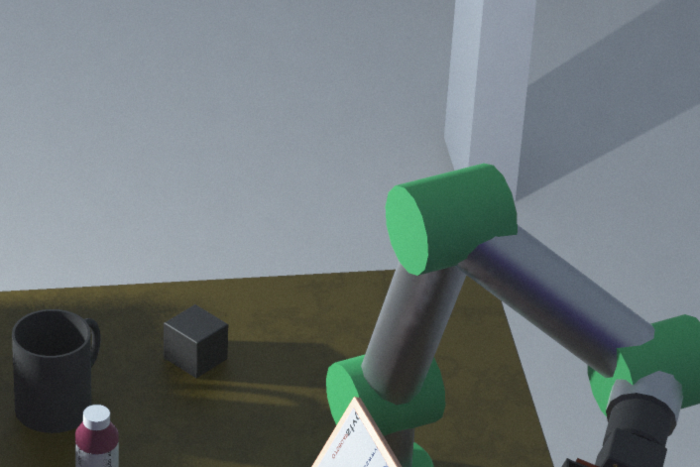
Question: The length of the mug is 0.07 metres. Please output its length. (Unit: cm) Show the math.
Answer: Real span = 7.0 cm (given)
There's nothing to calculate: the length is 7.0 cm.
